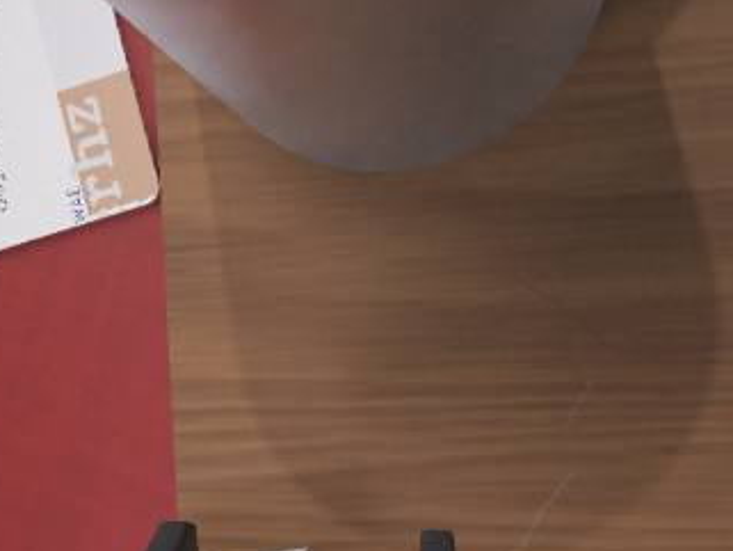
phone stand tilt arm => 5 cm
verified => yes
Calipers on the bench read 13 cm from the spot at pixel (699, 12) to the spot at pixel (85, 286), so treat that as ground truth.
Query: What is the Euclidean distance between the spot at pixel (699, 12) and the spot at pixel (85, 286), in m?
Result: 0.13
